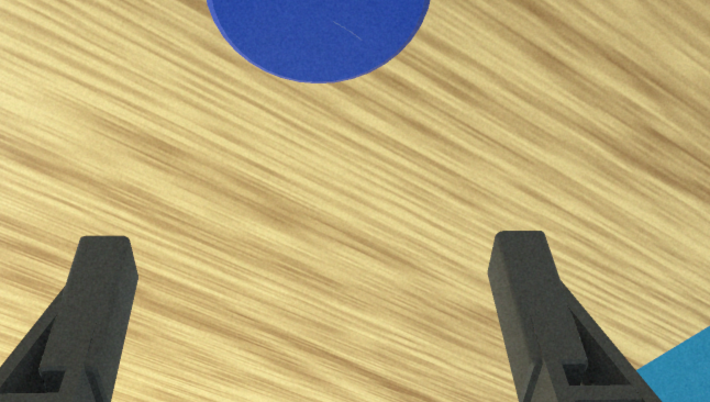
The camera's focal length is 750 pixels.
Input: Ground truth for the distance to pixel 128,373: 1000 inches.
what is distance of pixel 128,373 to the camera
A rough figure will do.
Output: 1000 inches can't be right. It looks like about 12 inches.
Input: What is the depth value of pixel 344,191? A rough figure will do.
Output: 9 inches
